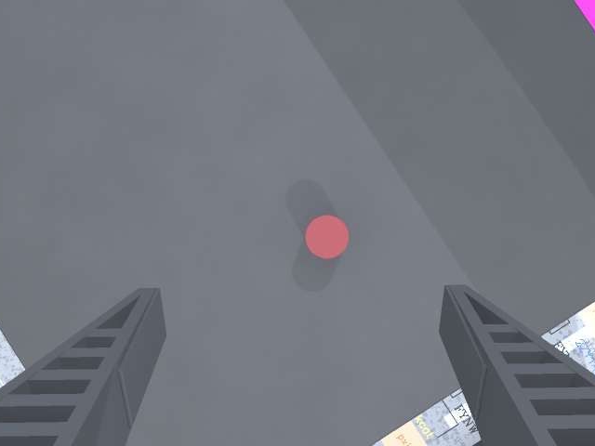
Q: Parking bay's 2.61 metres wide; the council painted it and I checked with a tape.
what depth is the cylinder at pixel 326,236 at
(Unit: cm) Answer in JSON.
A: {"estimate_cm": 36.9}
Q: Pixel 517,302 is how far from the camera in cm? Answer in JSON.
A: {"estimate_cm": 38.9}
